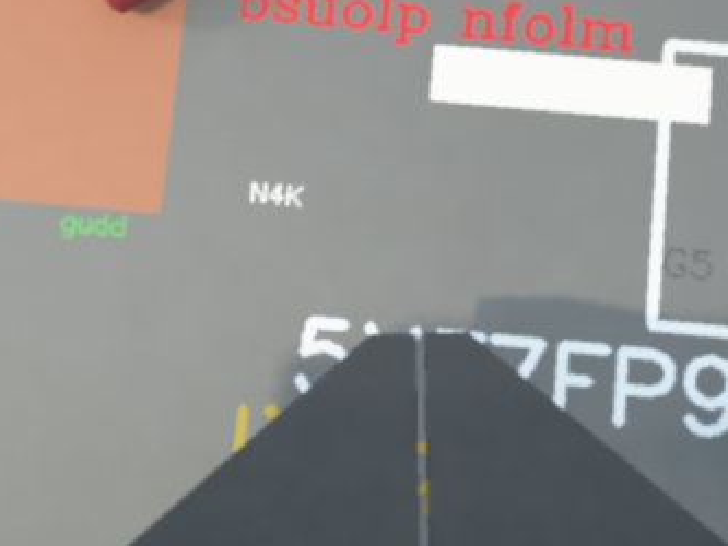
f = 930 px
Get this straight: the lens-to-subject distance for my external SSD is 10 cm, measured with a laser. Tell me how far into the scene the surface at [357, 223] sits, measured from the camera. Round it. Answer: 14 cm
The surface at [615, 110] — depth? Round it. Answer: 14 cm
